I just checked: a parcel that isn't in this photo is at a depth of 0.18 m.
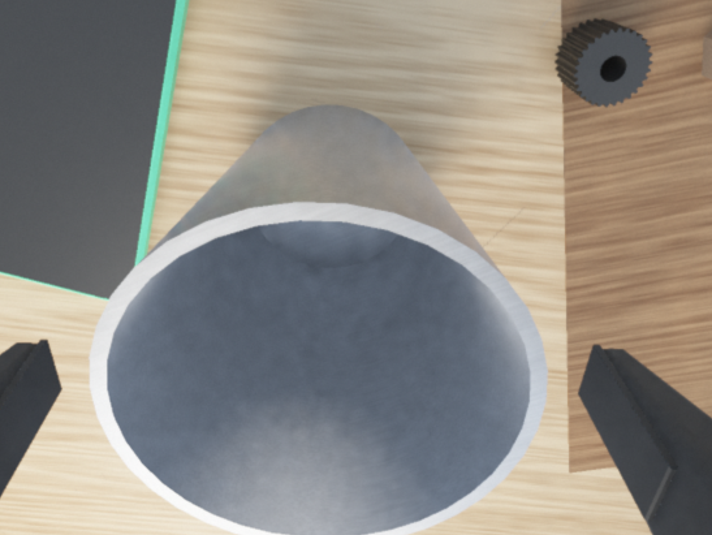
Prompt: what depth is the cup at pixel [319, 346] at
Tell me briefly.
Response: The depth of the cup at pixel [319, 346] is 0.176 m.

